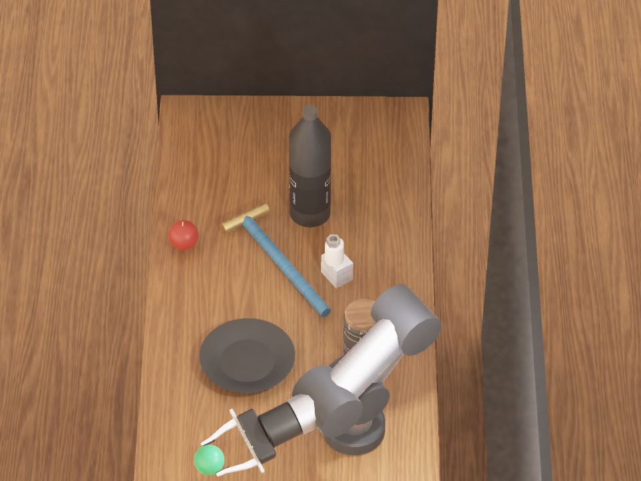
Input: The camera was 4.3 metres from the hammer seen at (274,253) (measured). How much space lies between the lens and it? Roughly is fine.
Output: 4.3 metres.
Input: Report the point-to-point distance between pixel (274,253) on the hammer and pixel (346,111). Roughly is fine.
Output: 0.4 metres.
